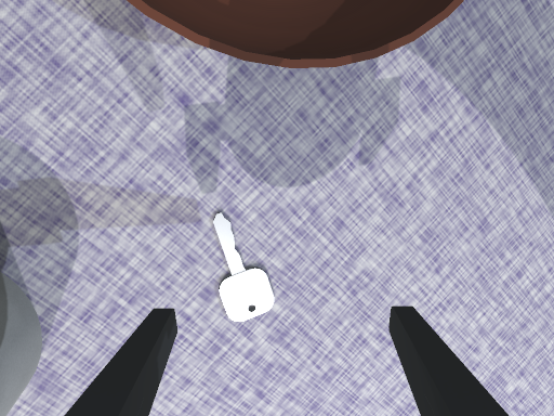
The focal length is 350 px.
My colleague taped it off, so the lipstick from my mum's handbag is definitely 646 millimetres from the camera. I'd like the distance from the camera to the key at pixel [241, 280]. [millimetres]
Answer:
about 183 millimetres
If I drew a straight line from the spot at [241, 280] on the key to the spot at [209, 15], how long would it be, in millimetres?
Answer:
about 122 millimetres
